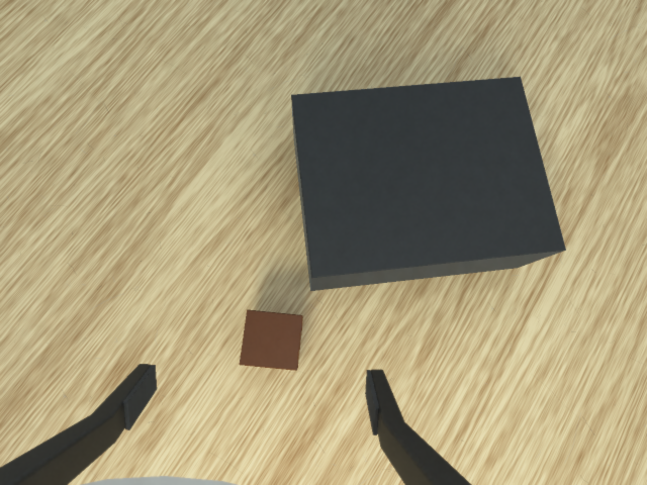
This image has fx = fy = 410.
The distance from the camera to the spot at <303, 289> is 0.31 m.
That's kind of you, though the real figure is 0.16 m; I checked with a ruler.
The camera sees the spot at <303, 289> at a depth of 0.16 m.
